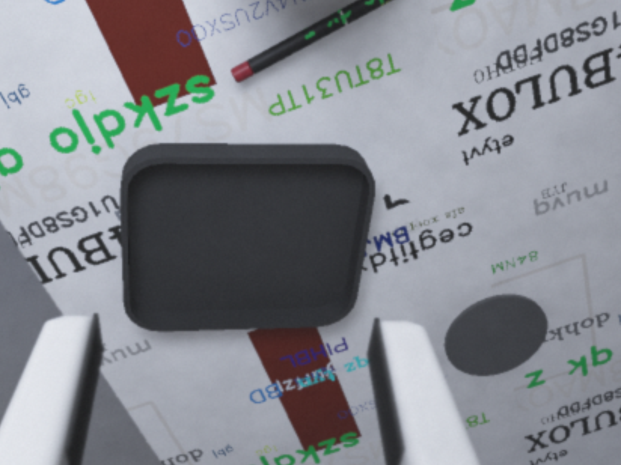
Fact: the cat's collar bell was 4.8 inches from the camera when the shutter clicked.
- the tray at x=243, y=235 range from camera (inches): 20.8
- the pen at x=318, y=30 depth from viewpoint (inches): 17.3
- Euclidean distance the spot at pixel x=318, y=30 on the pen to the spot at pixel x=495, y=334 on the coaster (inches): 13.1
